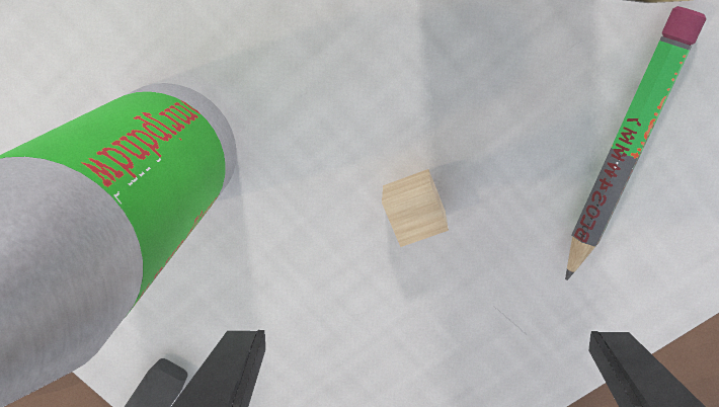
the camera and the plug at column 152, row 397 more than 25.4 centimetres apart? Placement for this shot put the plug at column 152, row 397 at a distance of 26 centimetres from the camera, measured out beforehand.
yes
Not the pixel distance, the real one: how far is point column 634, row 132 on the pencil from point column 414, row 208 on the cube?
It comes to 7.7 centimetres.
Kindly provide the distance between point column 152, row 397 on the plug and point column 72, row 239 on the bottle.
It comes to 15.4 centimetres.
